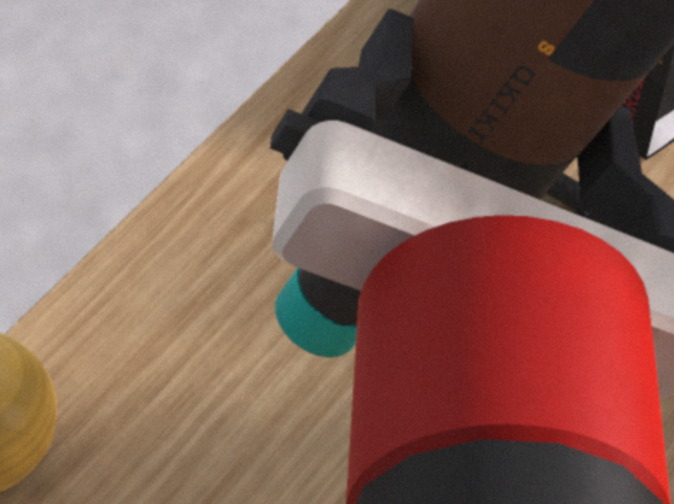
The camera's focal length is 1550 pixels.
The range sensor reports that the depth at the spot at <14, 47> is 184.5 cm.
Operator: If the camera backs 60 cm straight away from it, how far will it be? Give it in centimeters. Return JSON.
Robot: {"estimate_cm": 244.5}
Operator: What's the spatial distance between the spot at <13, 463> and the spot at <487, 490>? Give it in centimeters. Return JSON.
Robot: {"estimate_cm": 25.7}
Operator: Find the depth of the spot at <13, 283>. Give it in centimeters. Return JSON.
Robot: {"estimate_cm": 161.6}
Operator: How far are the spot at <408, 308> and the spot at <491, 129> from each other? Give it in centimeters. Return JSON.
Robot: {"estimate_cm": 8.5}
